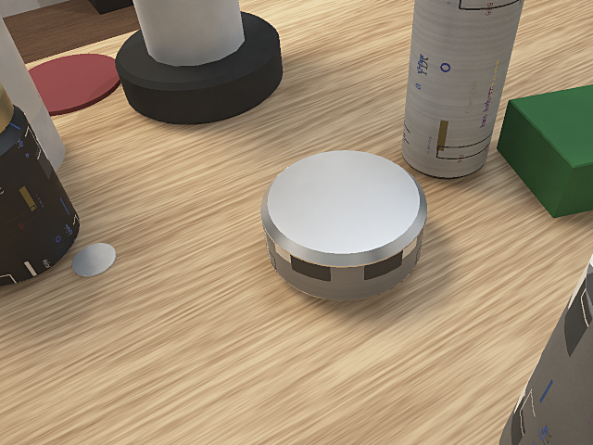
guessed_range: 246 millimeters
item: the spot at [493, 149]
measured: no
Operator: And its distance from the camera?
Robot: Roughly 332 millimeters.
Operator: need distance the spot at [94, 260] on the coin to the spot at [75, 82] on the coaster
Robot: My estimate is 212 millimeters.
